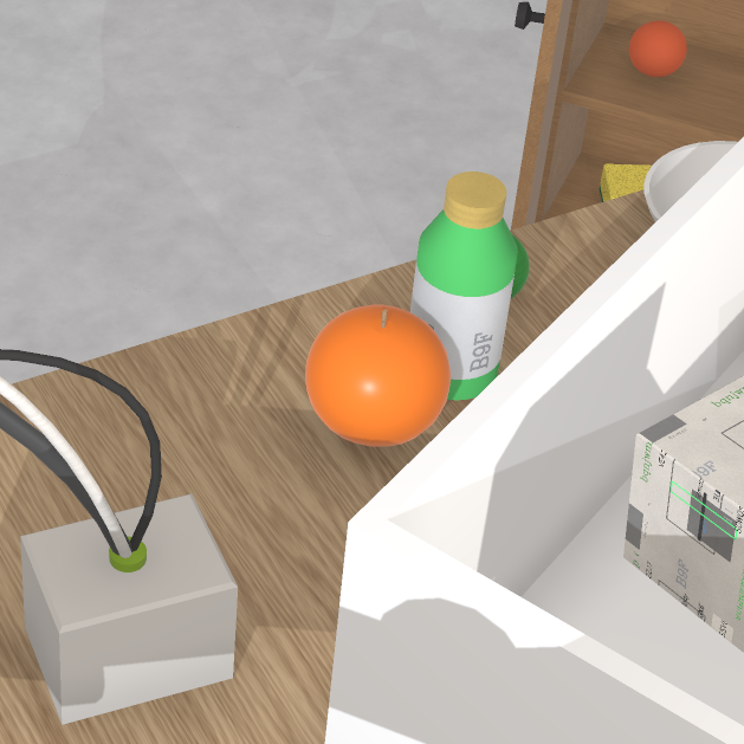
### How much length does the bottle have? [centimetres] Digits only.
10.7

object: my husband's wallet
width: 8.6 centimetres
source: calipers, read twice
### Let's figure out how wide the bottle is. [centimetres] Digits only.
4.9

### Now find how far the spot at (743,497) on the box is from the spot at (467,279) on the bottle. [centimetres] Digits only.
25.5

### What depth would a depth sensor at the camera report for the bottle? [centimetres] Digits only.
100.7

